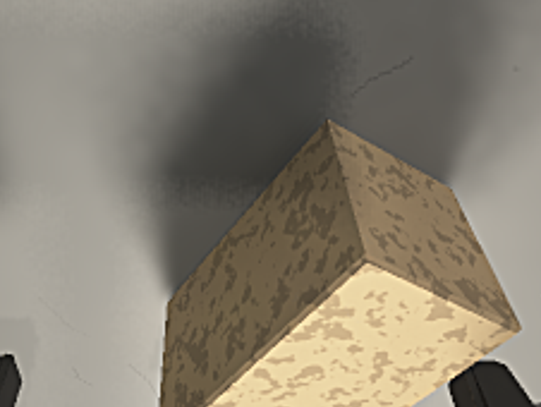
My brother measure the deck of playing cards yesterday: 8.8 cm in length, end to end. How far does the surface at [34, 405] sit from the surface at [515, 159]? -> 14.3 cm
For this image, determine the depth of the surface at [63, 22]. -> 9.6 cm
